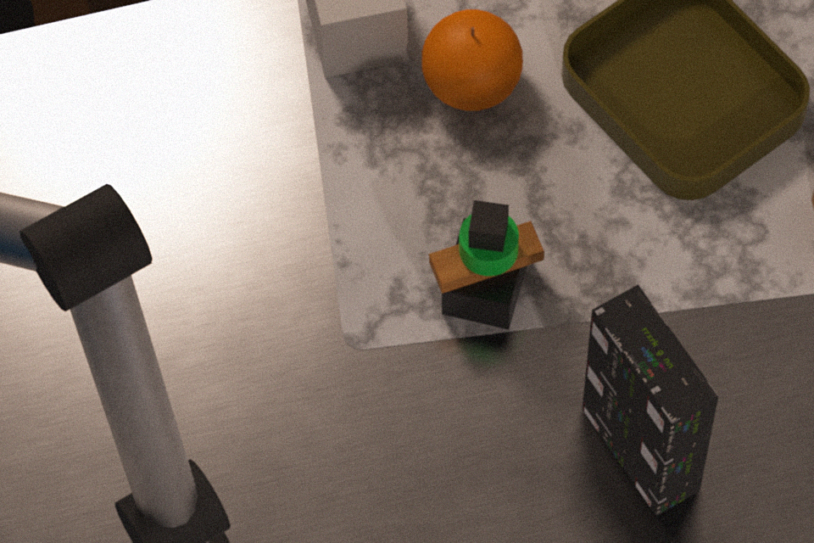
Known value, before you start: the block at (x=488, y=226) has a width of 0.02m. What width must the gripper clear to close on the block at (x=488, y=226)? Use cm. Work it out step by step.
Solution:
Physical size: about 2.0 cm, as given
So the width is 2.0 cm.
